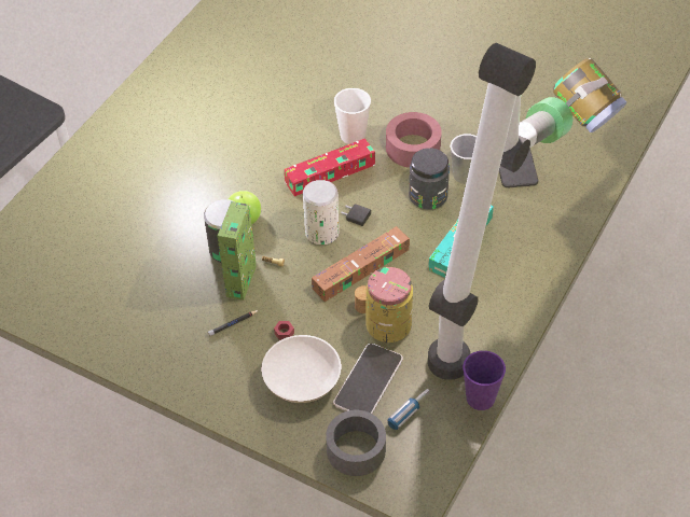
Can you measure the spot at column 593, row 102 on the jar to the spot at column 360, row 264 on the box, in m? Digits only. 0.52
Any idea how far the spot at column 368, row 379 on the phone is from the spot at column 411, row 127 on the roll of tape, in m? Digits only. 0.62
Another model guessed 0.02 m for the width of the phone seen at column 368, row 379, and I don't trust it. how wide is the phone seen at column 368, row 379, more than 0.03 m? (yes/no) Yes.
